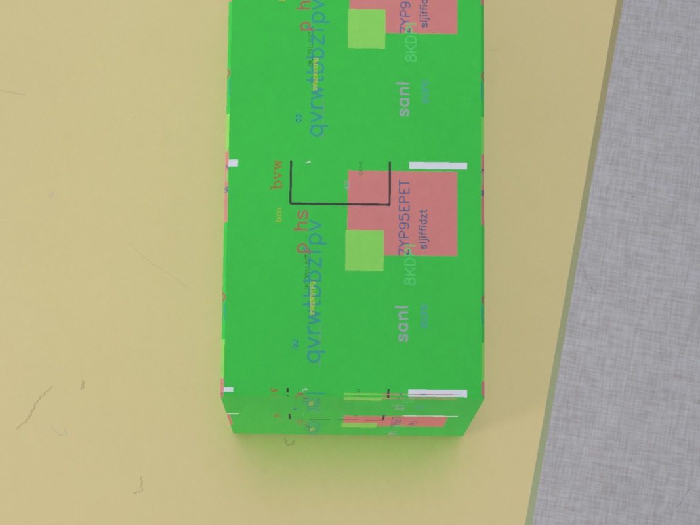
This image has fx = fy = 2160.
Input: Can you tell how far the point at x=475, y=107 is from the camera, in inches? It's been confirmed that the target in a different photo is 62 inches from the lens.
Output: 20.5 inches
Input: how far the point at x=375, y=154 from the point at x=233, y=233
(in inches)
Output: 1.5 inches
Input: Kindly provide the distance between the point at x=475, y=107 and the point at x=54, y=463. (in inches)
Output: 6.1 inches
